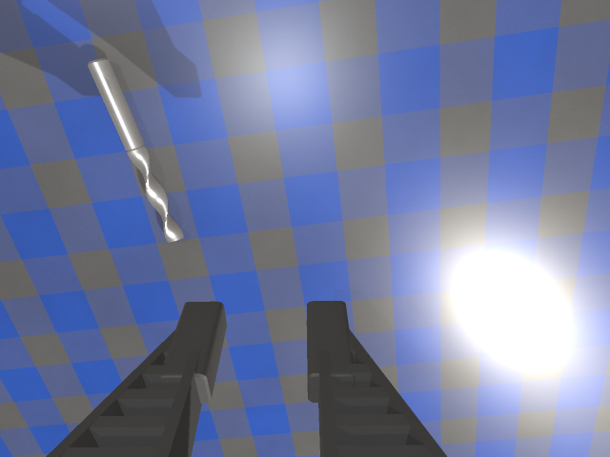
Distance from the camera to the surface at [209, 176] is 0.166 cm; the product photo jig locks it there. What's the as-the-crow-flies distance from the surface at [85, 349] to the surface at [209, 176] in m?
About 0.118 metres
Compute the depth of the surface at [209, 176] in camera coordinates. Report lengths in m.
That 0.166 cm doesn't fit this picture. I'd estimate 0.166 metres.
